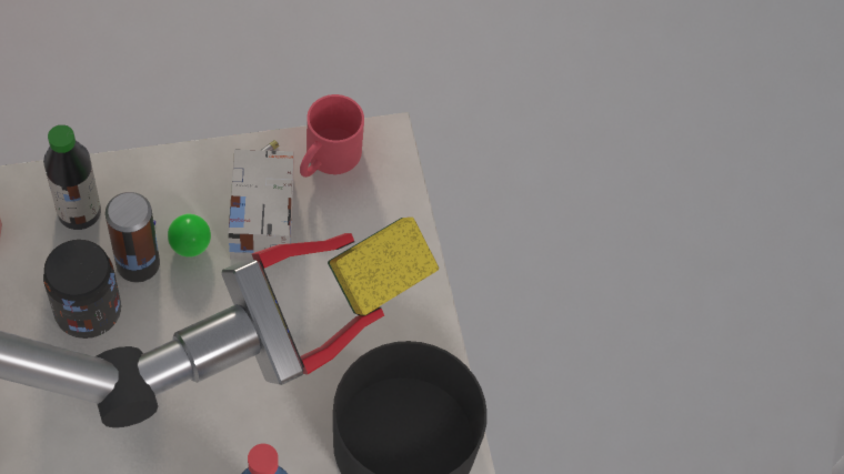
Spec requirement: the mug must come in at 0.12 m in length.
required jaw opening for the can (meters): 0.05
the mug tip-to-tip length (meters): 0.1
